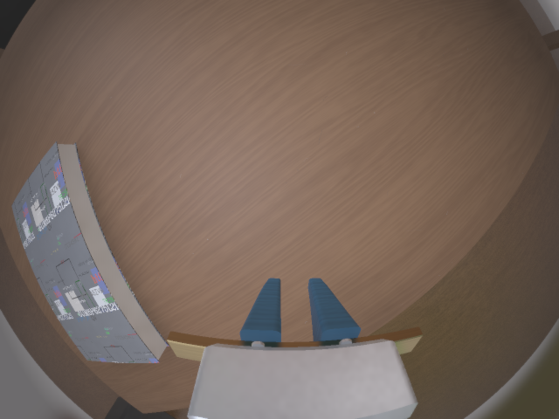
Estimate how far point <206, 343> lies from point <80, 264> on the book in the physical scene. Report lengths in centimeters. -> 17.4
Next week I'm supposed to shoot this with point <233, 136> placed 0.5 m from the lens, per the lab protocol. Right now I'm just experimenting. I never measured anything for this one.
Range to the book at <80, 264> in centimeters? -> 14.6
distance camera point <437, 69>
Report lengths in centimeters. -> 13.9
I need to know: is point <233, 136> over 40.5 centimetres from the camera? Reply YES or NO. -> NO
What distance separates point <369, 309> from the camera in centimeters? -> 18
